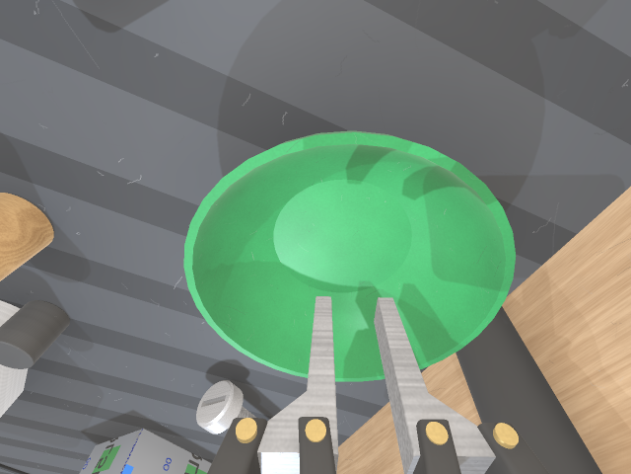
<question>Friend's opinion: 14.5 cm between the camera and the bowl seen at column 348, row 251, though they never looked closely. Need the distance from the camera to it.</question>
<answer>Around 14.1 cm</answer>
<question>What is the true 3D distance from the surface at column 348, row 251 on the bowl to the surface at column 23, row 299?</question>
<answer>Around 19.3 cm</answer>
